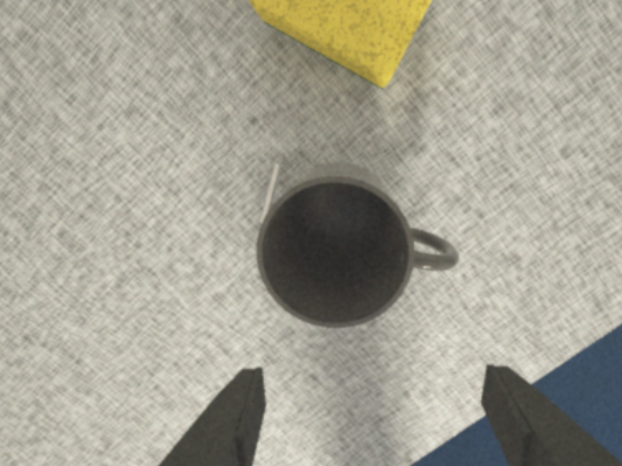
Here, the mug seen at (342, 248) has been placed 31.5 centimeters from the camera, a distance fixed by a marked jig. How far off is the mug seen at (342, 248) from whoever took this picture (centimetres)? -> The answer is 31.5 centimeters.
